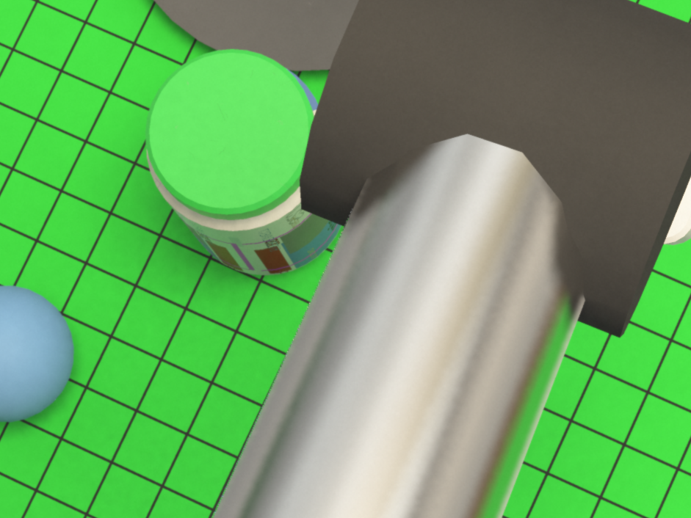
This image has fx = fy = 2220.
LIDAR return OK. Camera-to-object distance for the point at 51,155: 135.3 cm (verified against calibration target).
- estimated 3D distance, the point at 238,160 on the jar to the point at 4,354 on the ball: 19.1 cm
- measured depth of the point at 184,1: 134.4 cm
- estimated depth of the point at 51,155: 135.3 cm
